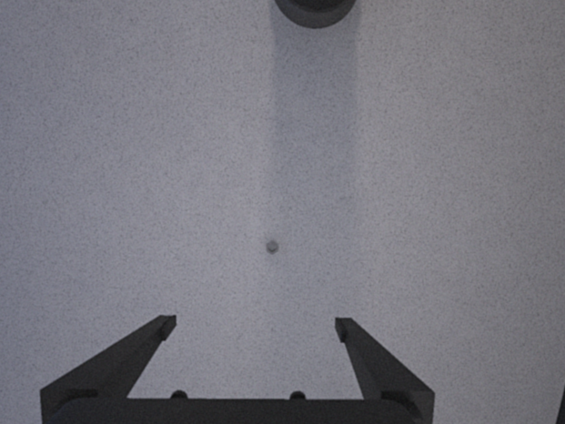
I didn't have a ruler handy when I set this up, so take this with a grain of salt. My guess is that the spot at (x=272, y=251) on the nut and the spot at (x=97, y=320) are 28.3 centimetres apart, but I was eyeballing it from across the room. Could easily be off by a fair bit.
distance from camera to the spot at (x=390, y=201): 28.6 centimetres
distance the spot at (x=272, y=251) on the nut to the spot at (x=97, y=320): 21.1 centimetres
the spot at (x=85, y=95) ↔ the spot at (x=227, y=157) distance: 15.6 centimetres
